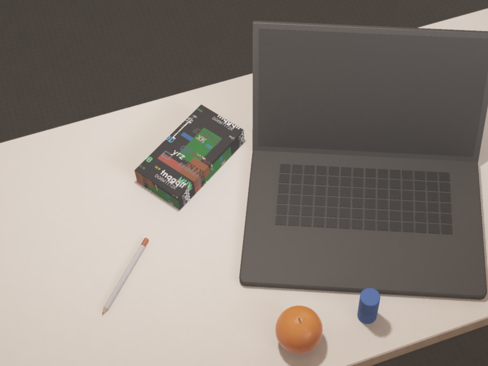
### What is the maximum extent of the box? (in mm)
166

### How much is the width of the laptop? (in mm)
354

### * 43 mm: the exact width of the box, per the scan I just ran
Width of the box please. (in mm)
43

